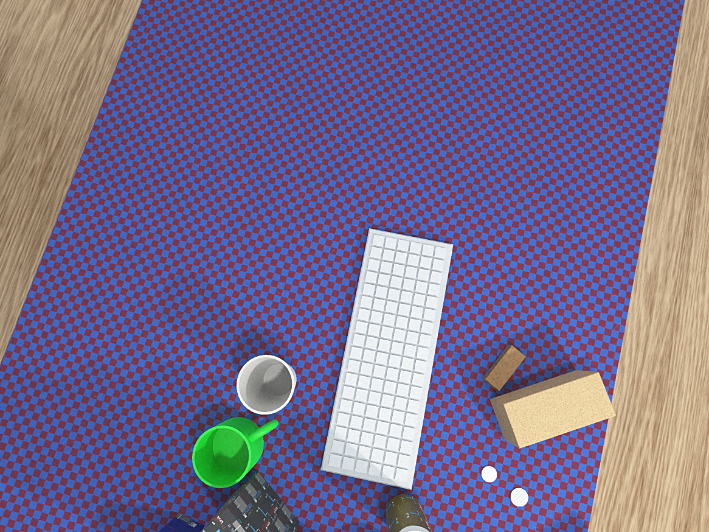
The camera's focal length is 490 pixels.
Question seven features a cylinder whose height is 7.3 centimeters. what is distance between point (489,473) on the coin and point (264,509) I get 31.6 centimeters.
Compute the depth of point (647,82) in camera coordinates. About 79.6 centimeters.
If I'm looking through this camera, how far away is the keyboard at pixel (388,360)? I'd say 70.8 centimeters.
